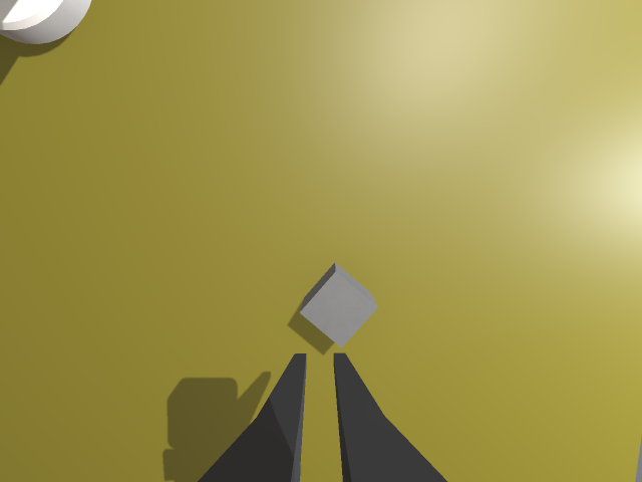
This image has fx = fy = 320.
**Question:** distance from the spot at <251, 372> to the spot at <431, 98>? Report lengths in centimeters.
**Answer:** 23.4

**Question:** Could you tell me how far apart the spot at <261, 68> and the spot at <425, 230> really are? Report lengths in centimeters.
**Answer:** 15.9

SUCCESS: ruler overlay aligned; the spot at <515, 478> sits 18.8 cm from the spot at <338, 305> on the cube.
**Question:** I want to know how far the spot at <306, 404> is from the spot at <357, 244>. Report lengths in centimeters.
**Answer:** 11.9

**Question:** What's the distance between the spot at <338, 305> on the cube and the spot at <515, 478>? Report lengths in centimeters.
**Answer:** 18.8

